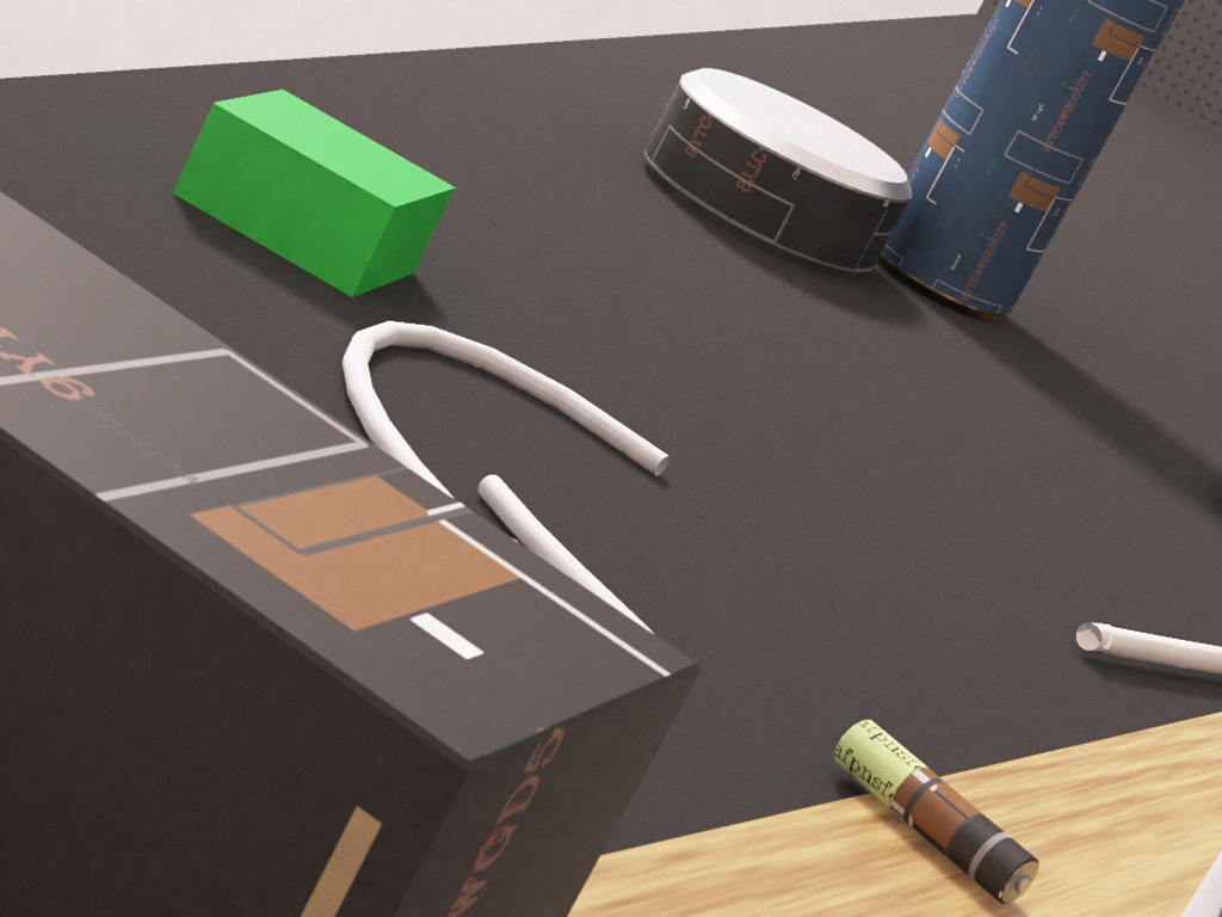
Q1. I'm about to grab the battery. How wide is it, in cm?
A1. 1

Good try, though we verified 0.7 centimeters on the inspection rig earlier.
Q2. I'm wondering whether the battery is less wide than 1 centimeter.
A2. yes

